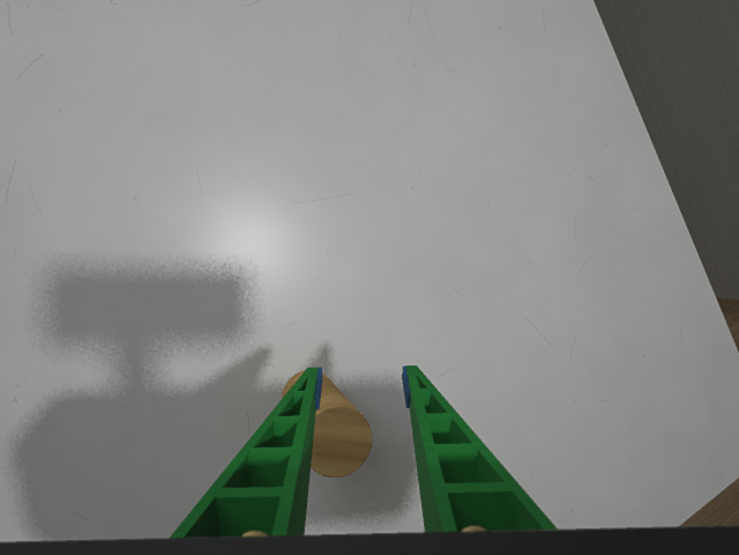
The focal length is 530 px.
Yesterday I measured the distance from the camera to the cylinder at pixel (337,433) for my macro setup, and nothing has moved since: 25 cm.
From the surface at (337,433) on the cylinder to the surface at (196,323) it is 12.2 cm.
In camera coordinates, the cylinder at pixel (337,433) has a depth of 25 cm.
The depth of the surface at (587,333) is 39.2 cm.
